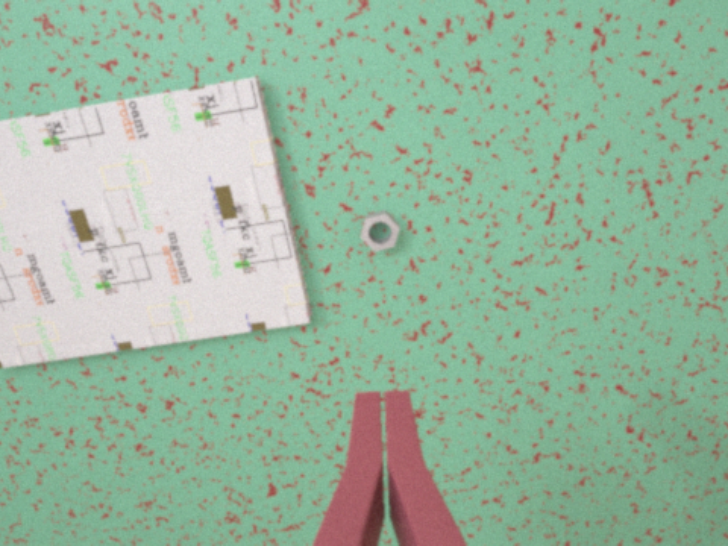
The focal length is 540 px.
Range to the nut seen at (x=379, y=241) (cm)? Relative to the camera, the nut seen at (x=379, y=241) sits at a depth of 30.5 centimetres.
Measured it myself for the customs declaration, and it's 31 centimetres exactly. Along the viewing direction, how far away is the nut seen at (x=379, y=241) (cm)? Relative to the camera, the nut seen at (x=379, y=241) sits at a depth of 31 centimetres.
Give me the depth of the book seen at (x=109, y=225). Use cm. The scene depth at the book seen at (x=109, y=225) is 30.6 centimetres.
